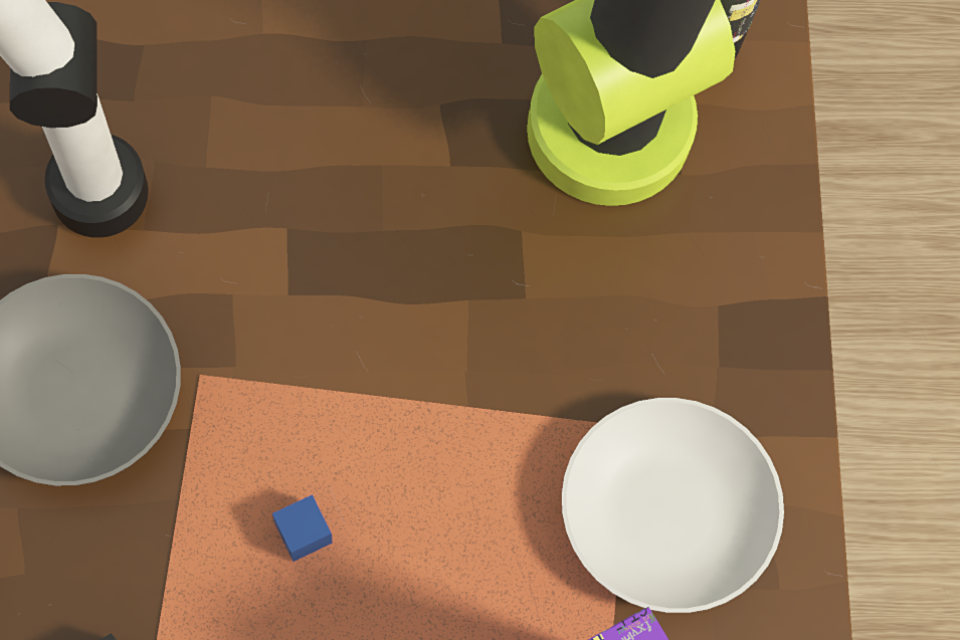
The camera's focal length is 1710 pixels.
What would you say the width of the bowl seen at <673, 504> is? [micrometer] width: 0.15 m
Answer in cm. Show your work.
True span: about 15.0 cm (as stated)
Answer: 15.0 cm
